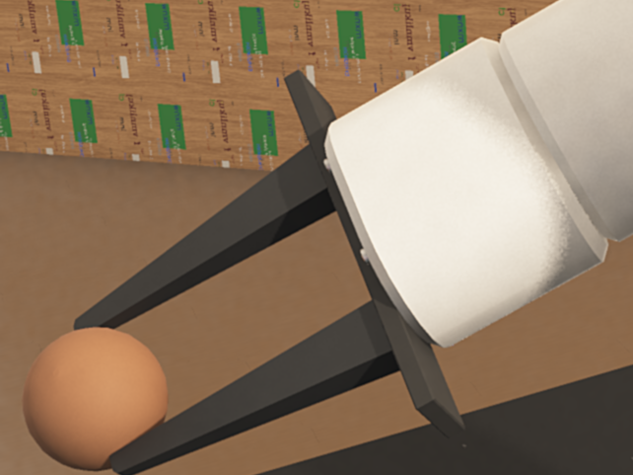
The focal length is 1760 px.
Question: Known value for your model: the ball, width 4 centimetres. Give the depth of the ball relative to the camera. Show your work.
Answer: Physical span ≈ 4.0 cm, as given
Edge pixels: (38, 444), (146, 348)
Span in the image = √((146 - 38)² + (444 - 348)²) = 144 px
Distance from the camera = focal length · physical span / span in the image = 1760 · 4.0 / 144 = 48.9 cm
